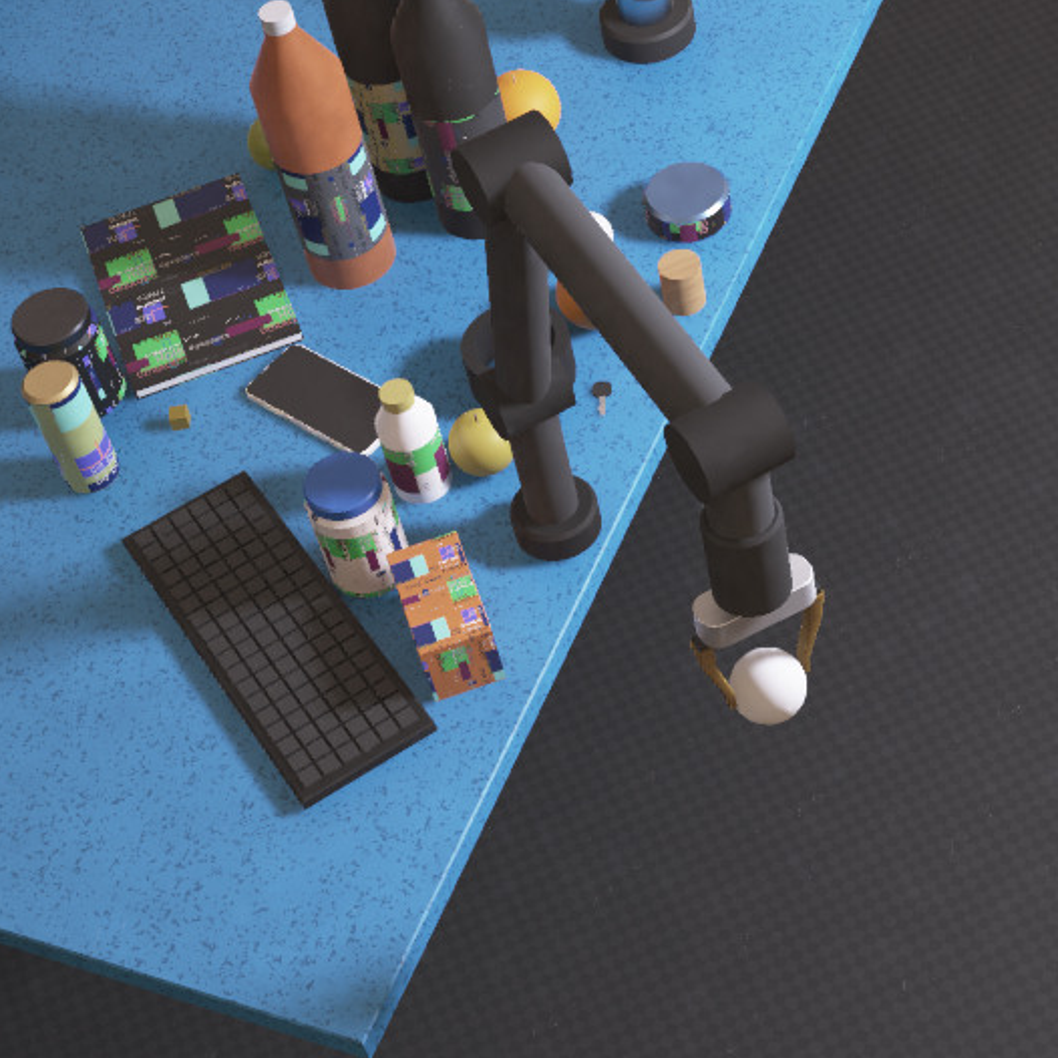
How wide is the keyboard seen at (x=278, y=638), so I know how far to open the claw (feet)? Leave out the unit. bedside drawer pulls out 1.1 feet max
0.4
